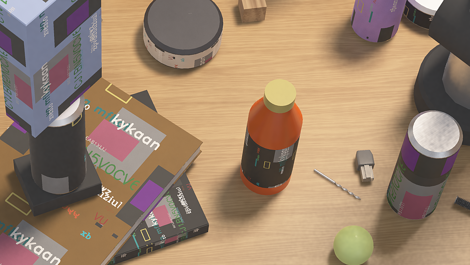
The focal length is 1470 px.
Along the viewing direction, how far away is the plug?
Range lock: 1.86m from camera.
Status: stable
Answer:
1.86m
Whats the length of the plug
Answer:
0.04m
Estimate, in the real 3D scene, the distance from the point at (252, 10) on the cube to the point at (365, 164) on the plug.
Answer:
0.27m
